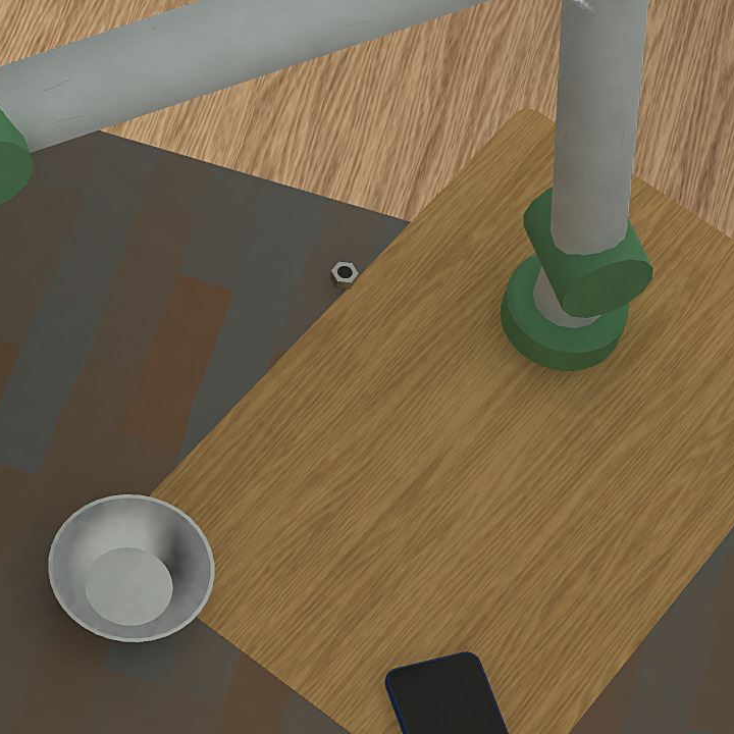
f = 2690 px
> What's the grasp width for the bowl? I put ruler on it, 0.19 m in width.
0.19 m.
